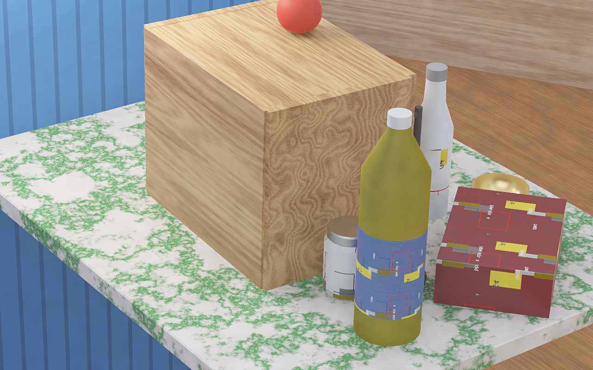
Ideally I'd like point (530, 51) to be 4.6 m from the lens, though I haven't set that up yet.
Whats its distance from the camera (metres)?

about 4.8 m

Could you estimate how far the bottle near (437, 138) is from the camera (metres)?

about 2.5 m

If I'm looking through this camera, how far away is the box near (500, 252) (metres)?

about 2.3 m

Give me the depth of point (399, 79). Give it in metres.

about 2.3 m

